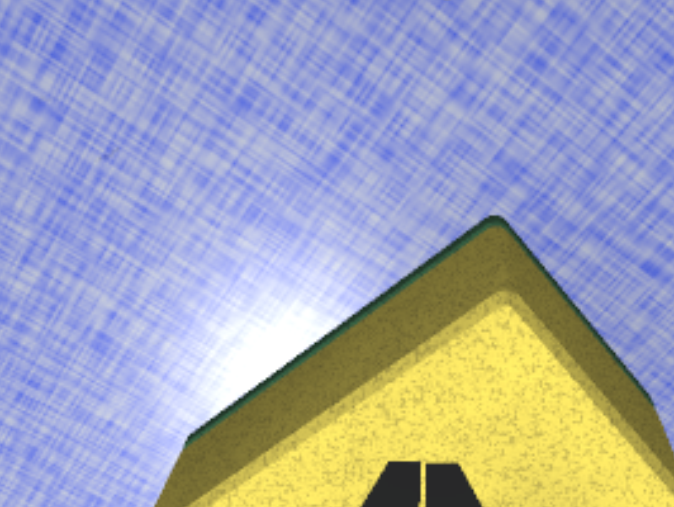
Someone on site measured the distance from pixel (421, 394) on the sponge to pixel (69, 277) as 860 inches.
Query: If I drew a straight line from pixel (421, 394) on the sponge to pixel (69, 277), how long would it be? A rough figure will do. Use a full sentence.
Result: I think there's been a mix-up: it looks like 4 inches, not 860 inches.
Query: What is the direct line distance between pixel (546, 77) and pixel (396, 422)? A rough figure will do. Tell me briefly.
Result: I get 3 inches.
